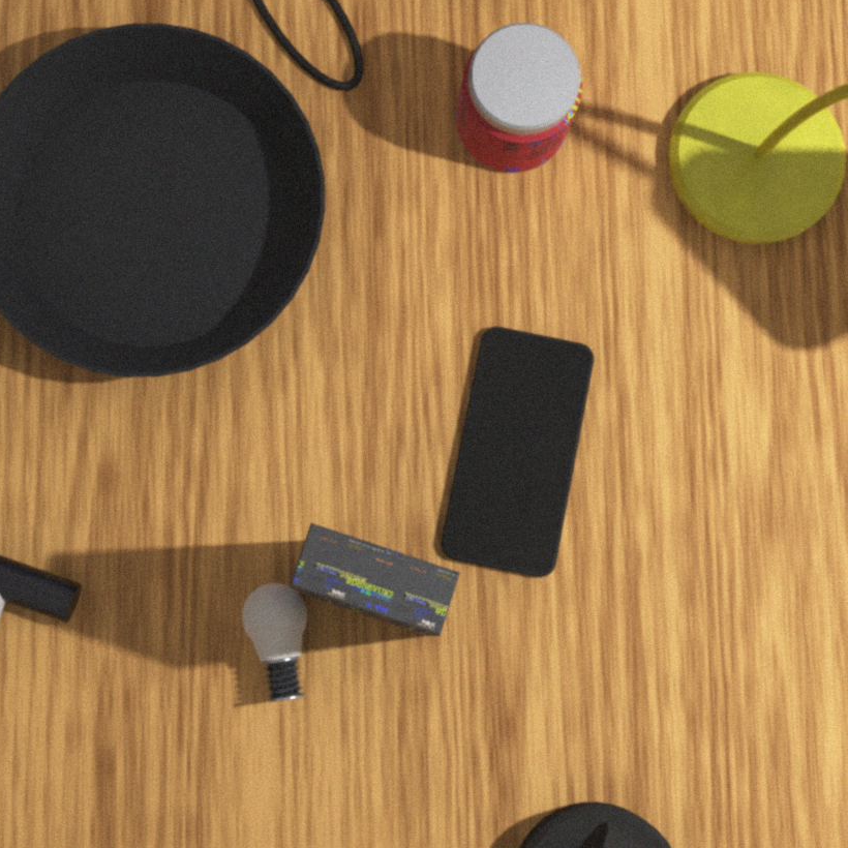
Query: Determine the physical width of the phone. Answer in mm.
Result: Around 76 millimeters, I'd say.
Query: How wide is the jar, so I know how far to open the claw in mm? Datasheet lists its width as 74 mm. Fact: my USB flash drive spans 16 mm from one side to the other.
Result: It's 74 millimeters.
